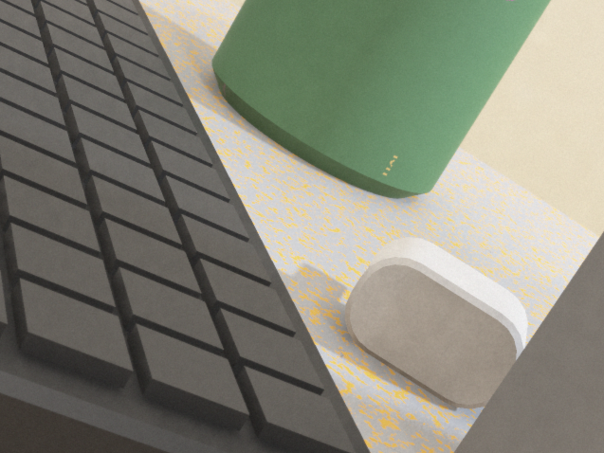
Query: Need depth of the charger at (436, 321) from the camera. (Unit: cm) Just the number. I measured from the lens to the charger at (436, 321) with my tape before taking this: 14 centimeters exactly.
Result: 14
